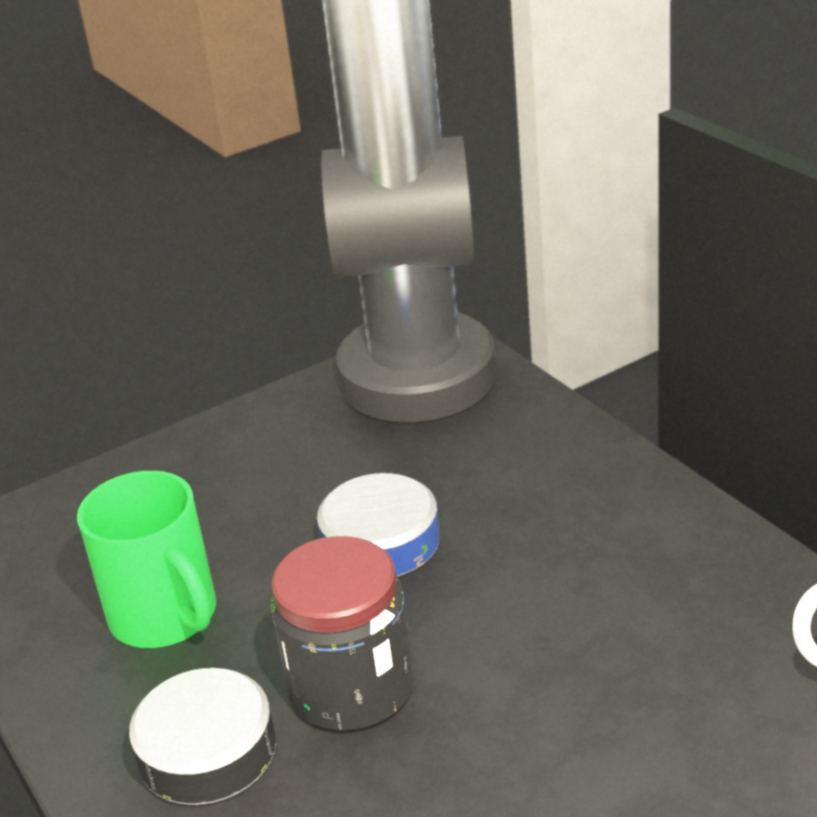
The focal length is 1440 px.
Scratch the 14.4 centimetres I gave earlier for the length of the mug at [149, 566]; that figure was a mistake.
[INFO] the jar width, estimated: 7.9 centimetres
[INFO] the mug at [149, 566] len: 11.9 centimetres
